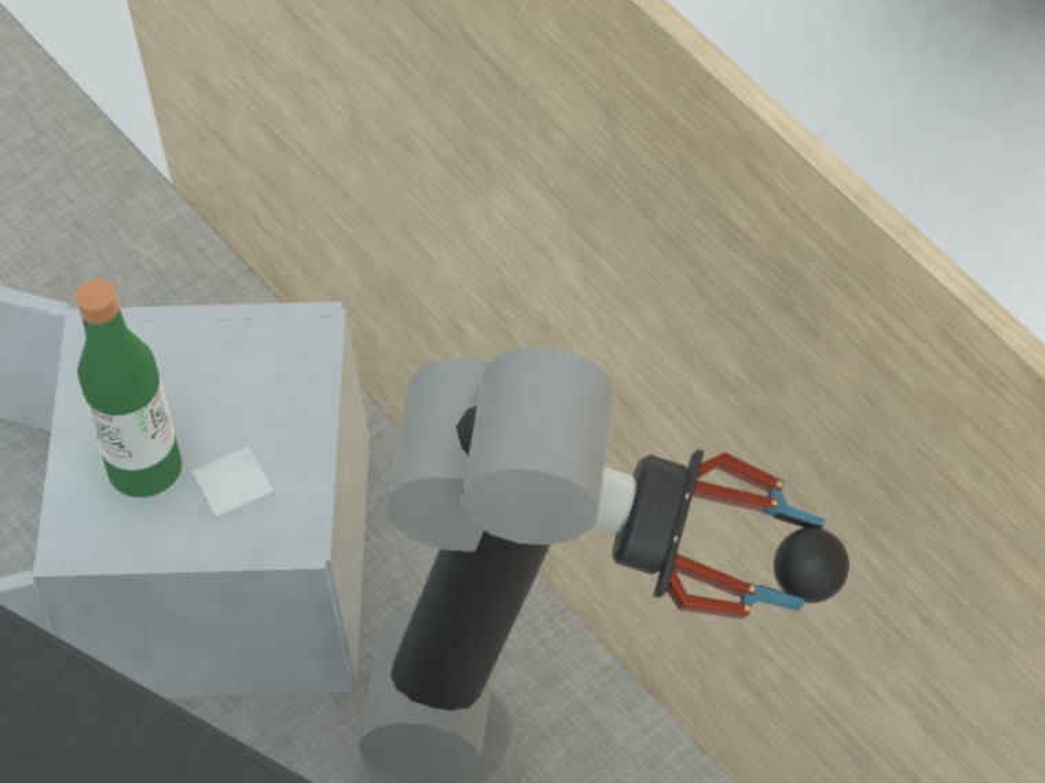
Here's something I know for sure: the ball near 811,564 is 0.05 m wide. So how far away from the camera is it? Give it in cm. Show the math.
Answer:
Physical span = 5.0 cm (as stated)
Opposite edges: (774, 565), (848, 565)
Span in pixels = 848 - 774 = 74 px
Focal length ≈ 3300 px
Distance from the camera = focal length * physical span / span in pixels = 3300 * 5.0 / 74 = 223.0 cm
